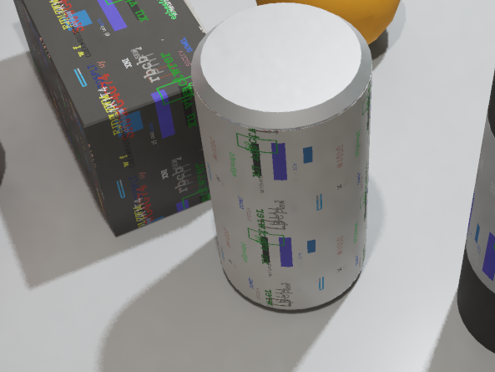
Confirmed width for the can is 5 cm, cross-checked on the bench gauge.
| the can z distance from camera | 27 cm |
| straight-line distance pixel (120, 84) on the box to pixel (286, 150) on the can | 8 cm |
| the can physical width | 5 cm |
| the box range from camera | 32 cm |
